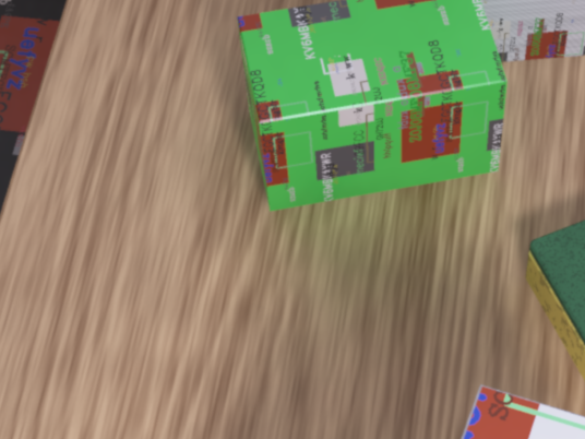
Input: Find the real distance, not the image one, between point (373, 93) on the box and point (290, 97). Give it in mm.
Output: About 38 mm
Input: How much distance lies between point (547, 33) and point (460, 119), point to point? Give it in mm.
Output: About 94 mm
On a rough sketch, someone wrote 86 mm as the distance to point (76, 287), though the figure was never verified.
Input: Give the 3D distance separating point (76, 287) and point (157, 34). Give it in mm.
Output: About 159 mm
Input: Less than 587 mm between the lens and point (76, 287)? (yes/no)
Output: No
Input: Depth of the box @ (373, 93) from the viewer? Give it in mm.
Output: About 699 mm
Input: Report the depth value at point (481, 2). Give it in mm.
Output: About 727 mm
